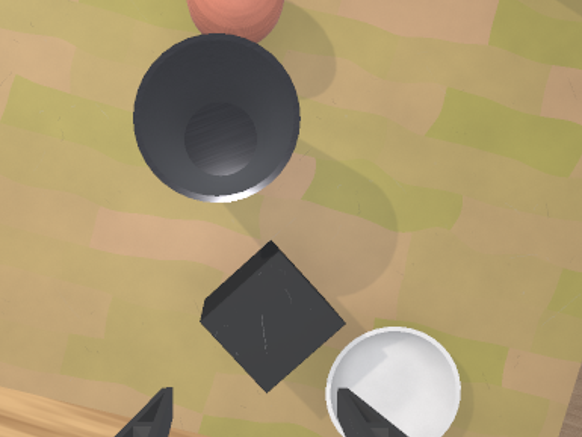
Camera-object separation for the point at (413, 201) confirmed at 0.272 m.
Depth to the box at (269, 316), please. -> 0.216 m
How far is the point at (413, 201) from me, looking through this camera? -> 0.272 m
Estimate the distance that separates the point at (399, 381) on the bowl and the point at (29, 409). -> 0.259 m
